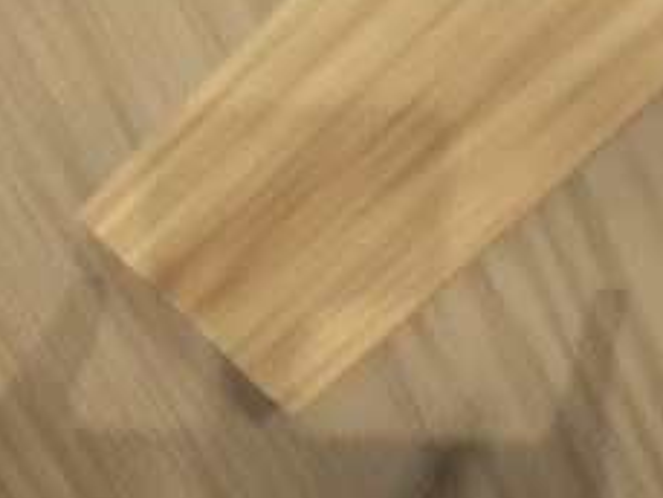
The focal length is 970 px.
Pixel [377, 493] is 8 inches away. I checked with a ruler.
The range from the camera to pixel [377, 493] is 8 inches.
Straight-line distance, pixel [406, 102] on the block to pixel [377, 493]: 4 inches.
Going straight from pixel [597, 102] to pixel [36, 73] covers 4 inches.
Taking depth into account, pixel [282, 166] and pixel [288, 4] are 1 inch apart.
